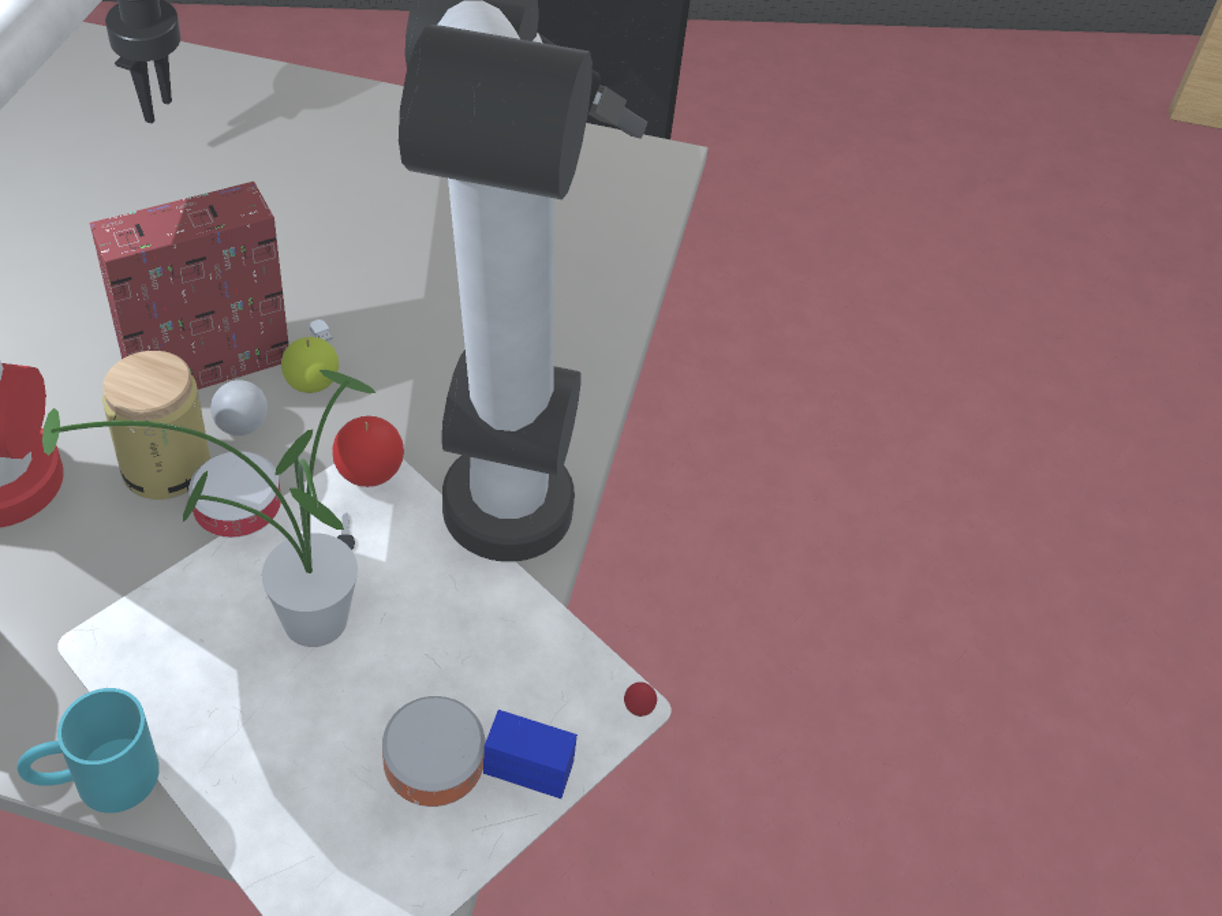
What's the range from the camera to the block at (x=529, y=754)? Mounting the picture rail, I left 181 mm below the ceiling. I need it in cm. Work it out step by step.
True span ≈ 7.2 cm
Edge pixels: (486, 739), (570, 767)
Span in pixels = sqrt((570 - 486)^2 + (767 - 739)^2) = 89 px
Focal length ≈ 1340 px
Depth = focal length * true span / span in pixels = 1340 * 7.2 / 89 = 108.4 cm
